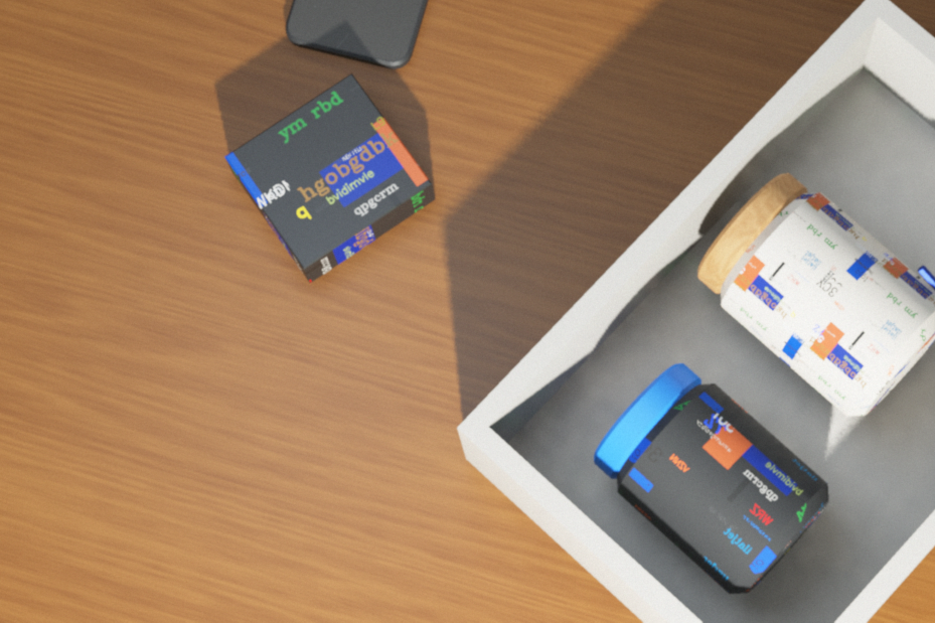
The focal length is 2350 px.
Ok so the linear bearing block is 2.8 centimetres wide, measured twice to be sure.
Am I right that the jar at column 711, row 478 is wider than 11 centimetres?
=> no
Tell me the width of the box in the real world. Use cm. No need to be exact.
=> 8
